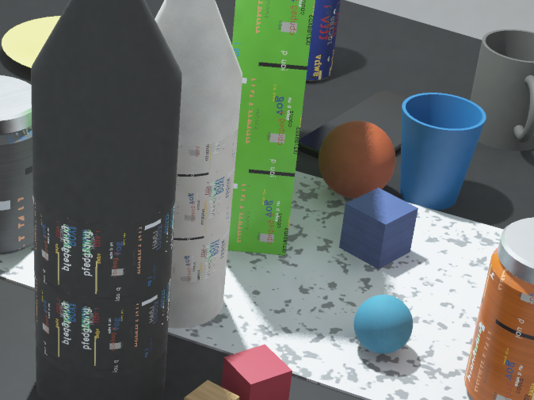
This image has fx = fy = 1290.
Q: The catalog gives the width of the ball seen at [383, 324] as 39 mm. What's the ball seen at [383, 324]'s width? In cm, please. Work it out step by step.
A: True span = 3.9 cm (your figure)
Answer: 3.9 cm
